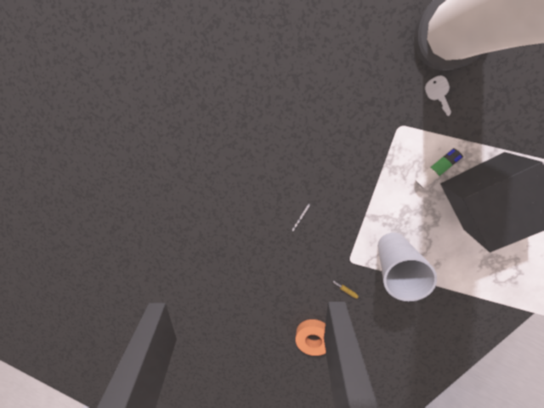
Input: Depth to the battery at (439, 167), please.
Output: ~16.1 inches.
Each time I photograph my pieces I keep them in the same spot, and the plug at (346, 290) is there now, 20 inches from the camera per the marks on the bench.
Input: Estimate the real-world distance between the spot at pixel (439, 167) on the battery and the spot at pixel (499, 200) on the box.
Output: ~3.3 inches.
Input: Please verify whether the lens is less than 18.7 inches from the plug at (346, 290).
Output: No.
